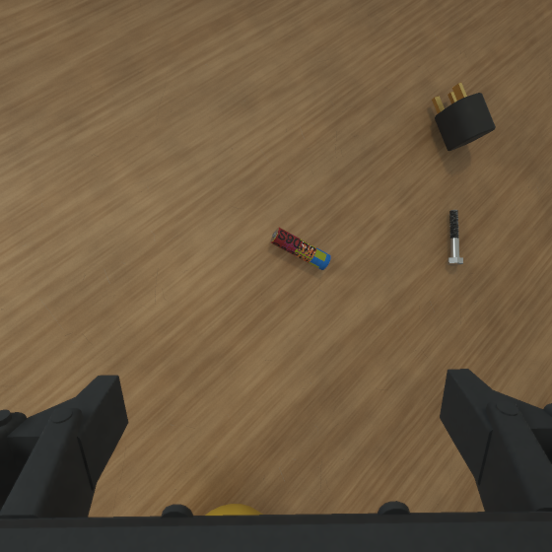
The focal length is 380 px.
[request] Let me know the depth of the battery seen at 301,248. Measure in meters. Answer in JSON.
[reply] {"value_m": 0.303}
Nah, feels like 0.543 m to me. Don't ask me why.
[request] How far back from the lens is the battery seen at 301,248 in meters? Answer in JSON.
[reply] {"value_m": 0.303}
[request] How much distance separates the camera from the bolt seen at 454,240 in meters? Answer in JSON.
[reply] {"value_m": 0.361}
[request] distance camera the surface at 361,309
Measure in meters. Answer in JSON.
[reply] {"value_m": 0.331}
